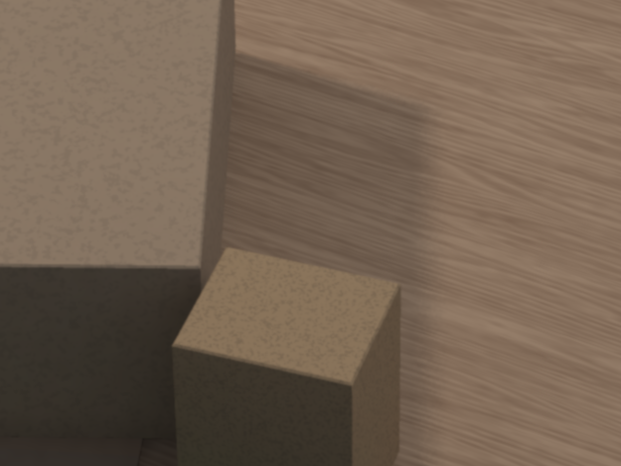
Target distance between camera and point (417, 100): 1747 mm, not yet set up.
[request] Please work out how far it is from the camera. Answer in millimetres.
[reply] 1417 mm
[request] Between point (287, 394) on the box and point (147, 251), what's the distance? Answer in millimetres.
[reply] 79 mm
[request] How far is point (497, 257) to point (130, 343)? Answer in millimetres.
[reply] 182 mm
